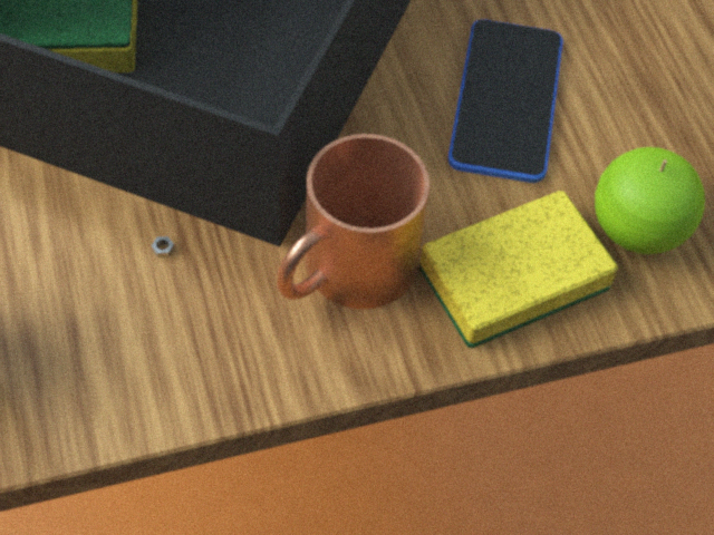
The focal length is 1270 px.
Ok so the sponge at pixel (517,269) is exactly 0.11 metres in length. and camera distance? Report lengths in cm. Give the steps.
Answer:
Real size ≈ 11.0 cm (given)
Edges: (438, 300), (593, 234)
Apparent size = sqrt((593 - 438)^2 + (300 - 234)^2) = 168 px
Depth = focal length * real size / apparent size = 1270 * 11.0 / 168 = 83.2 cm
